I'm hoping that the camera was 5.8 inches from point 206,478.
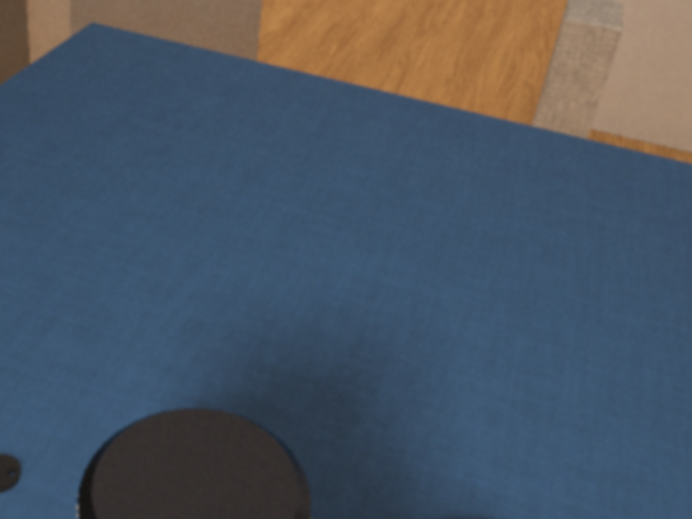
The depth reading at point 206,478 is 10.1 inches.
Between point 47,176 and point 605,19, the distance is 38.1 inches.
